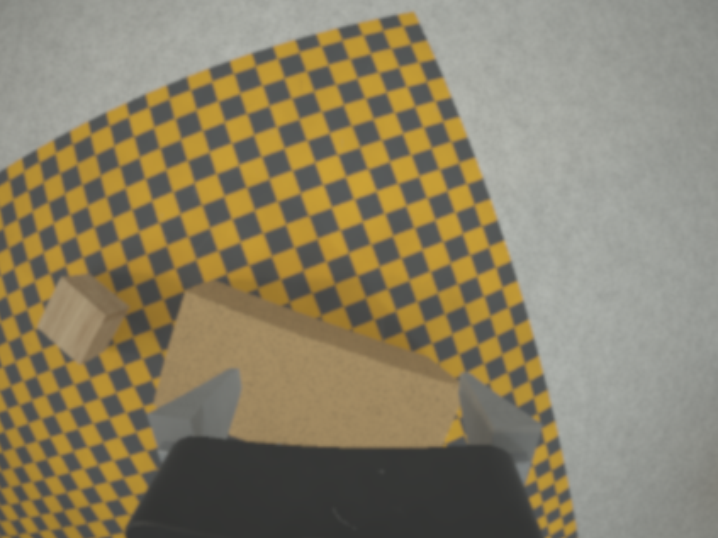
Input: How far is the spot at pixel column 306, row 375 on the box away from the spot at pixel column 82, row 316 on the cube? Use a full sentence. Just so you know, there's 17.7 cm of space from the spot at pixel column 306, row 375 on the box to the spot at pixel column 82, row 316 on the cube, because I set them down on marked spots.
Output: The segment joining the spot at pixel column 306, row 375 on the box and the spot at pixel column 82, row 316 on the cube has a length of 17.7 cm.
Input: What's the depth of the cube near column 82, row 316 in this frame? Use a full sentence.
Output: The camera depth at the cube near column 82, row 316 is 26.6 cm.
